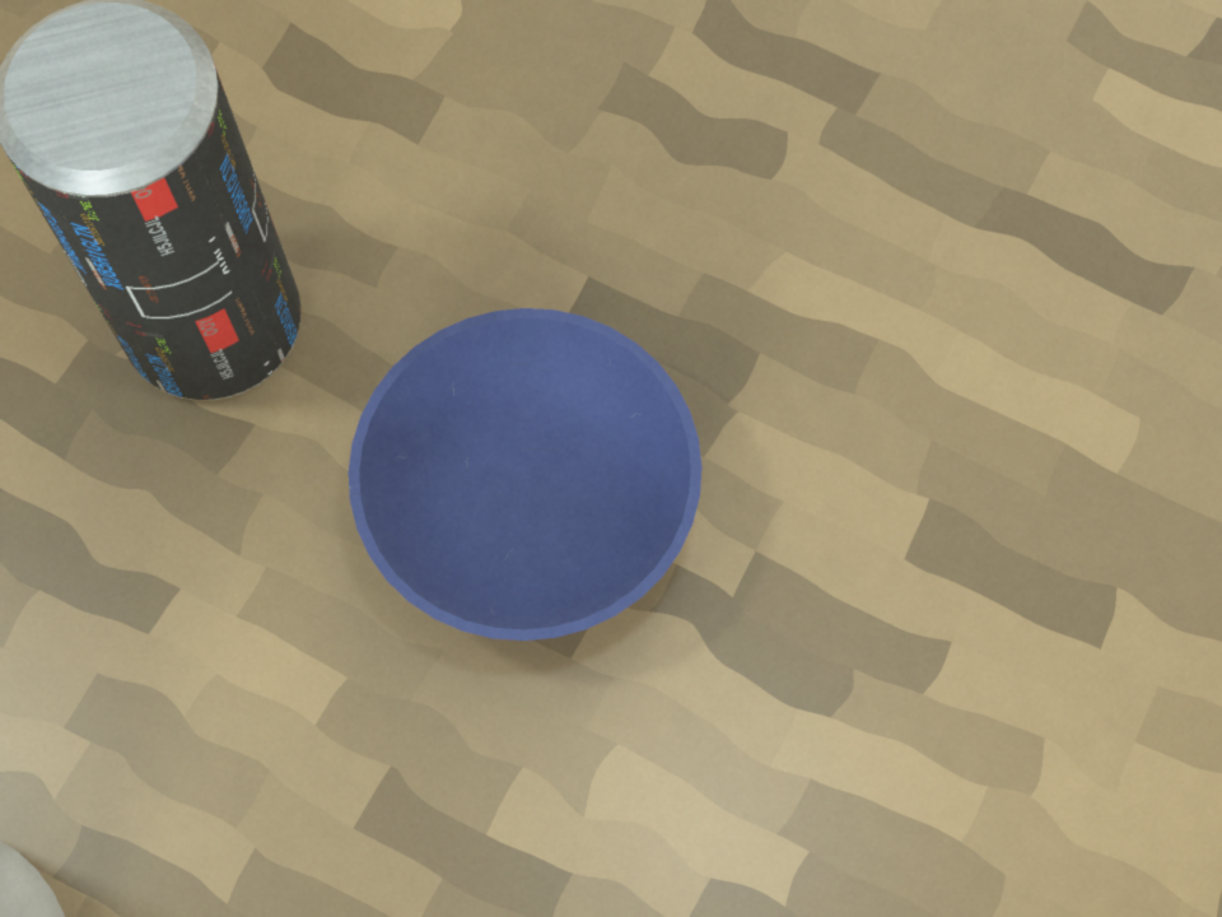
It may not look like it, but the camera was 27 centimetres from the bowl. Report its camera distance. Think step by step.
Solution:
Distance ≈ 27.0 cm, as given
No estimate is needed, so the answer is 27.0 cm.
